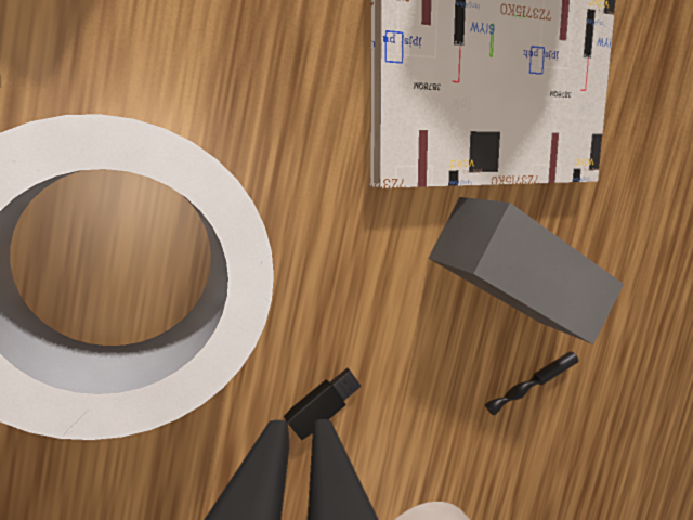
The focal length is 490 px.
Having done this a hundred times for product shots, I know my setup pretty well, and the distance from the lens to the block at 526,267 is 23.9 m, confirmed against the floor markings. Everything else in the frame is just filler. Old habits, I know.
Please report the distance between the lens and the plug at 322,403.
24.6 centimetres

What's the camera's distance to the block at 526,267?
About 23.9 centimetres, going by the photo. Is 23.9 m a typo?

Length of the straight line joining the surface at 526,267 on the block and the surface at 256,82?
15.4 centimetres

